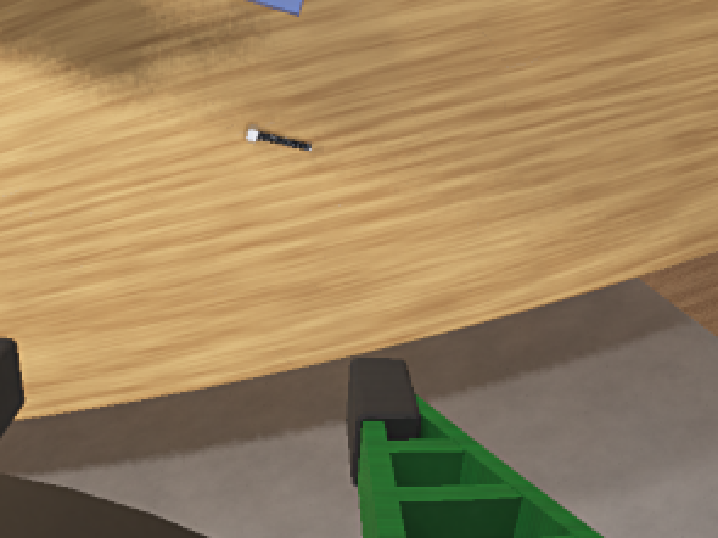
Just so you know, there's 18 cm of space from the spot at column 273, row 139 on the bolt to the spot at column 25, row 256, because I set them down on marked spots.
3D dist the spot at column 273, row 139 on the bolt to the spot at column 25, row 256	18 cm
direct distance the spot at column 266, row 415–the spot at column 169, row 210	66.5 cm
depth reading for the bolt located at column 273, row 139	40.6 cm
